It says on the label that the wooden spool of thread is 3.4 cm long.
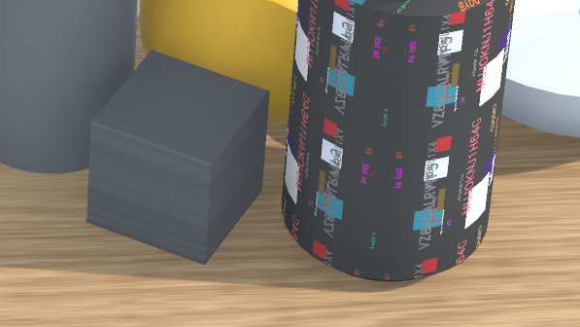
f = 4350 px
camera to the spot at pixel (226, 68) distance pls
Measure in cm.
140 cm.
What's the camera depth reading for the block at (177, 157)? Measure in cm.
137 cm.
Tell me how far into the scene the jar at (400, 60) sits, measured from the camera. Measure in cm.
132 cm.
